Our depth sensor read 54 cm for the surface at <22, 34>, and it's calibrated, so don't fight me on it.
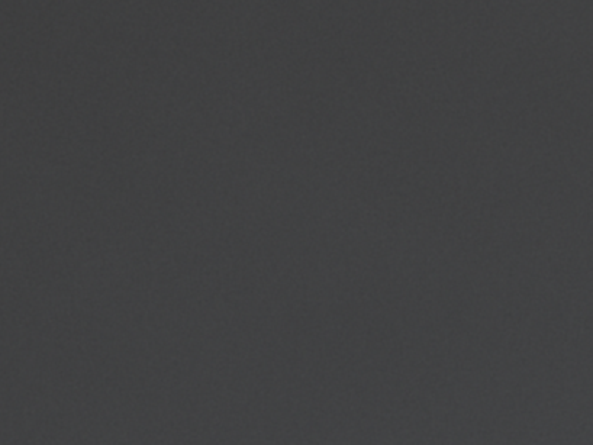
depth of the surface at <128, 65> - 54 cm
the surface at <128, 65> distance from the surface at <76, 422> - 7 cm
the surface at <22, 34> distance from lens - 54 cm
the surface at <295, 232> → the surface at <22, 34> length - 7 cm
